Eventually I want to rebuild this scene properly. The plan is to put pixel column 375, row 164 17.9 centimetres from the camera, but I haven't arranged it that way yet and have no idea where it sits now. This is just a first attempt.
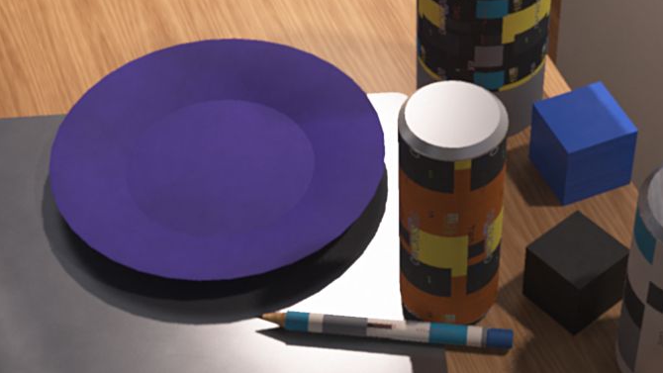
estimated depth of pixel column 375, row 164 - 90.1 centimetres
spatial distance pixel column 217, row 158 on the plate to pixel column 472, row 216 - 20.4 centimetres
